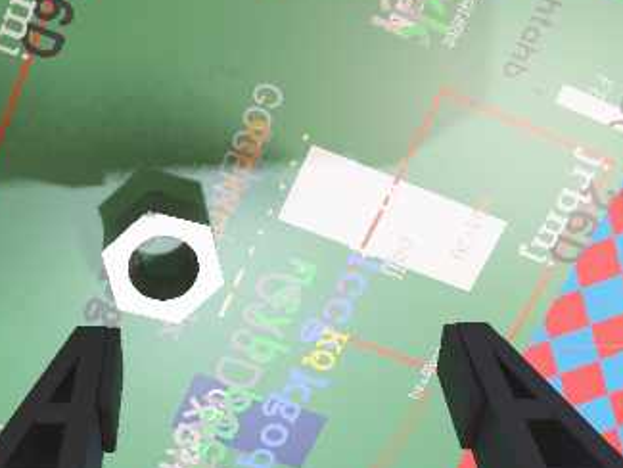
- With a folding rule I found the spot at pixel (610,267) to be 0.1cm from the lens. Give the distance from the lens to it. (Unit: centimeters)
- About 20.8cm, going by the photo. Is 0.1cm a typo?
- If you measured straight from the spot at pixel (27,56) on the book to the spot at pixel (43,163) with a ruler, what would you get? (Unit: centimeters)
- around 2cm
